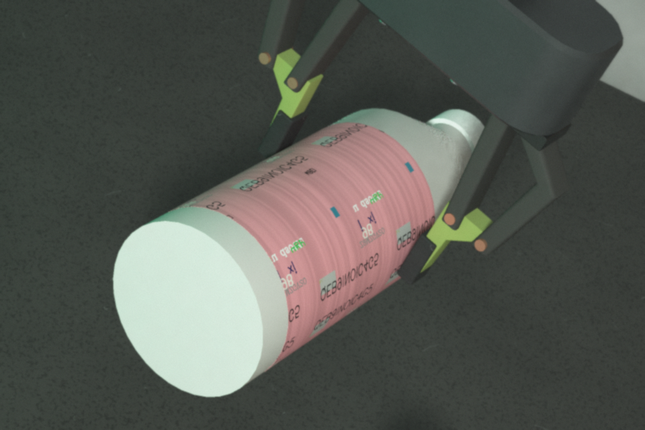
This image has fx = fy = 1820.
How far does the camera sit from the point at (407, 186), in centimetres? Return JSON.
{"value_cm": 69.3}
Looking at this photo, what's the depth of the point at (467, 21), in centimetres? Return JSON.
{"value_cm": 62}
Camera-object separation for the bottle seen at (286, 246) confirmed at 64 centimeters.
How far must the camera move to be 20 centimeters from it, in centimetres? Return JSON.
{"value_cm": 44}
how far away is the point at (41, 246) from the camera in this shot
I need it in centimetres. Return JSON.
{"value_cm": 83.6}
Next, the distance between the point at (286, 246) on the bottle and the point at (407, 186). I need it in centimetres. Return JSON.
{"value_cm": 7.7}
